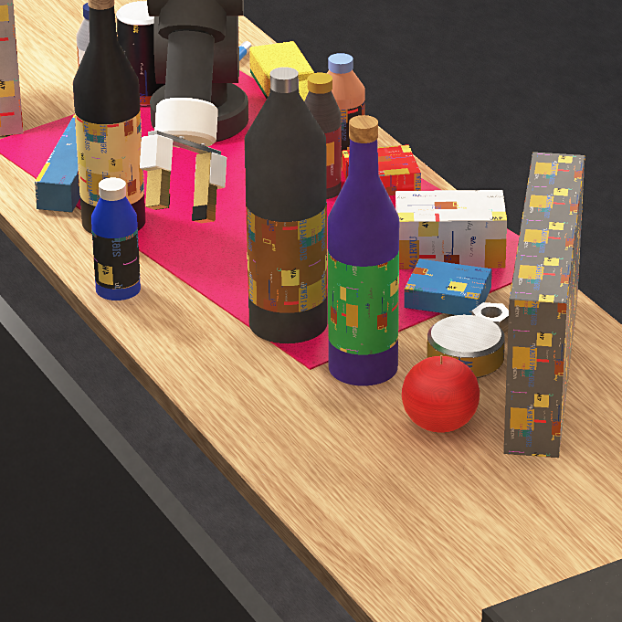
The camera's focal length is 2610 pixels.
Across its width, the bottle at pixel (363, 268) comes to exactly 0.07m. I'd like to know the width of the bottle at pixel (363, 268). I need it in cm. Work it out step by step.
Physical span = 7.0 cm (given)
Answer: 7.0 cm
